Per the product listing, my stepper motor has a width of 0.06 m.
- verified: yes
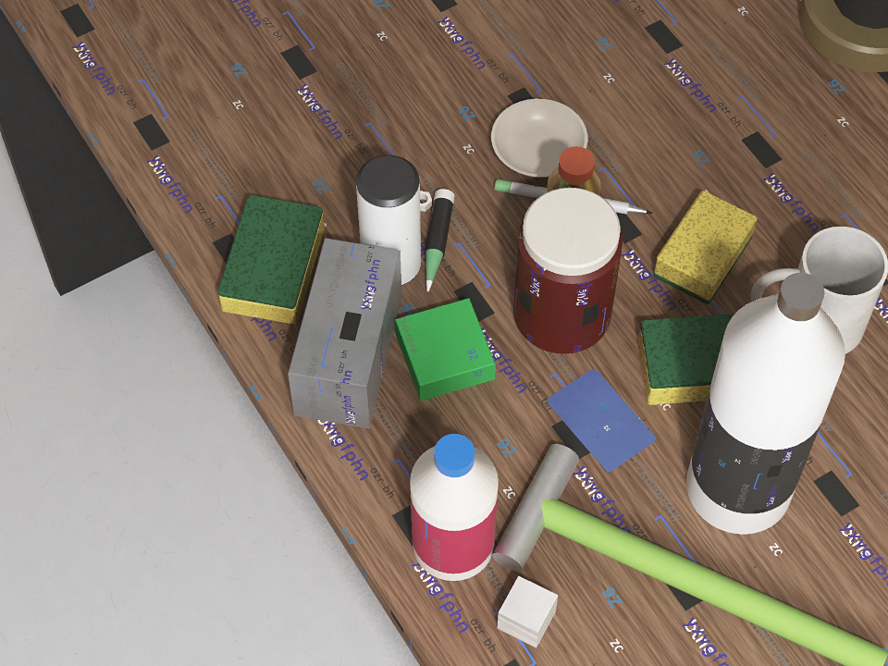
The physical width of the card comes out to 0.05 m.
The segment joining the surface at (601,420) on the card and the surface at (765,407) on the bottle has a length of 0.26 m.
